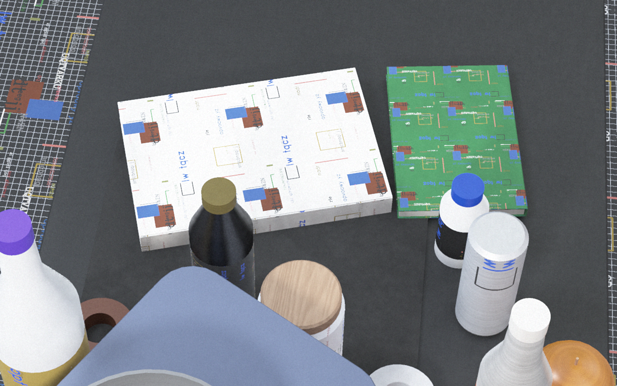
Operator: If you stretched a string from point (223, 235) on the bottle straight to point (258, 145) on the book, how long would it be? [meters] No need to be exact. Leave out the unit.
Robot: 0.2
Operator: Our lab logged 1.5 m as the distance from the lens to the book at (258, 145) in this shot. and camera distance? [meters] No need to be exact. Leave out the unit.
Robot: 1.5
